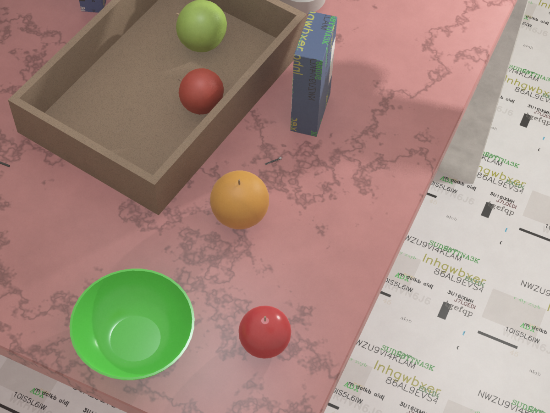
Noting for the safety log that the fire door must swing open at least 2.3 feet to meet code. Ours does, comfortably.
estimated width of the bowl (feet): 0.5
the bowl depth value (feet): 4.7
